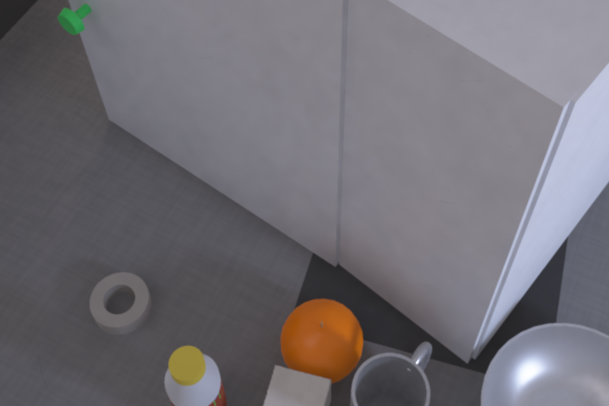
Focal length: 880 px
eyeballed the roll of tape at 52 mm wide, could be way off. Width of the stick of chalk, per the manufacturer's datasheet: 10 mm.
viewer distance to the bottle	750 mm
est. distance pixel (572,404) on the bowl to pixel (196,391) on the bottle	364 mm
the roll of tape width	58 mm
